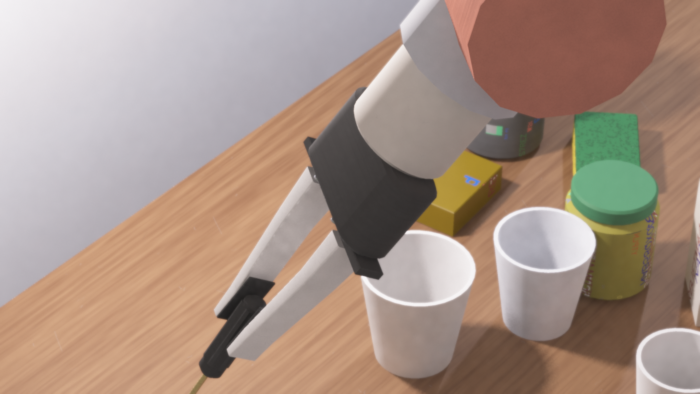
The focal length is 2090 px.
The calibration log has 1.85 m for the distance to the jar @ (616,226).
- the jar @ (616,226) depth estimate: 1.85 m.
